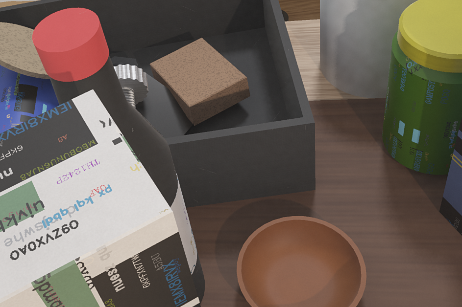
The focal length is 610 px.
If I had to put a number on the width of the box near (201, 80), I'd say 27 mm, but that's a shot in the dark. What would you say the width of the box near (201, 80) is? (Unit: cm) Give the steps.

Depth ≈ 51.1 cm
Endpoints: (172, 94), (230, 63)
Apparent size = √((230 − 172)² + (94 − 63)²) = 66 px
Real size = depth × apparent size / focal length = 51.1 × 66 / 610 = 5.5 cm
